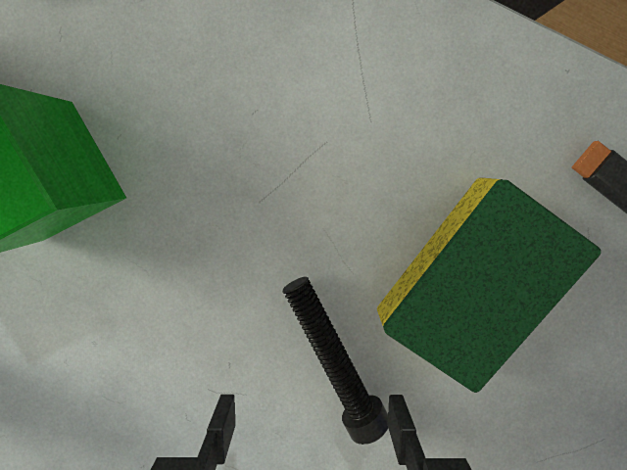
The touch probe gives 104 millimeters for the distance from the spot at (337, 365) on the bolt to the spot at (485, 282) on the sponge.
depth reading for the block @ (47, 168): 185 millimeters.
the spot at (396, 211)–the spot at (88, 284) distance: 218 millimeters.
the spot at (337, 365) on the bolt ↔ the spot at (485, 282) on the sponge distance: 104 millimeters.
